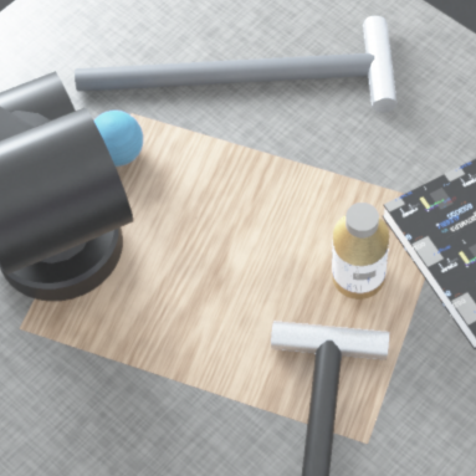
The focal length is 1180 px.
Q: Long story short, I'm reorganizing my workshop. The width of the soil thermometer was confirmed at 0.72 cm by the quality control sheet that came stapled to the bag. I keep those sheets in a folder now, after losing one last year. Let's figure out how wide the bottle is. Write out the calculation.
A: Distance: about 109.2 cm
Endpoints: (333, 249), (387, 252)
Size in the image = sqrt((387 - 333)^2 + (252 - 249)^2) = 54 px
True size = distance * size in the image / focal length = 109.2 * 54 / 1180 = 5.0 cm
